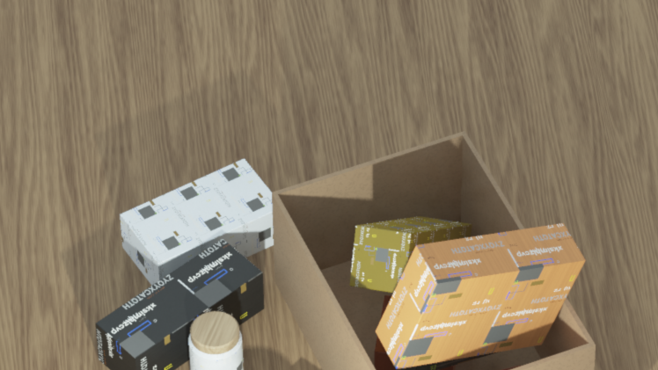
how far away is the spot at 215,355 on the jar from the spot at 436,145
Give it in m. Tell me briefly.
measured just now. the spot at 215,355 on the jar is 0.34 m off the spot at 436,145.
0.34 m
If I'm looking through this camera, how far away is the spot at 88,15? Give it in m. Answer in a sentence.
It's 4.5 m away.
